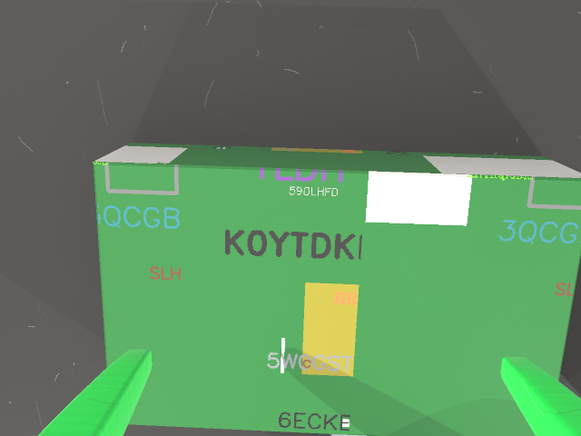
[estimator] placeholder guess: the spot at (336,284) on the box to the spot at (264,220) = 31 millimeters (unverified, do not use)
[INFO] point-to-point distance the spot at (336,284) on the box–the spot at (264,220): 35 millimeters
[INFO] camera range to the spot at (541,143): 240 millimeters
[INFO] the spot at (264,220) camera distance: 204 millimeters
